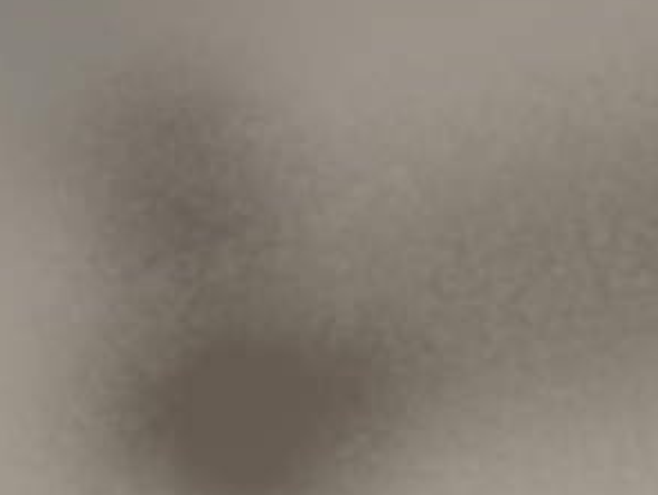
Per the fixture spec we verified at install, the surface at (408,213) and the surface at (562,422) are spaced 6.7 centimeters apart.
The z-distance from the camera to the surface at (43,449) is 26.4 centimeters.
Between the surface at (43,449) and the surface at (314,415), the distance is 7.3 centimeters.
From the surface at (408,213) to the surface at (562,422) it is 6.7 centimeters.
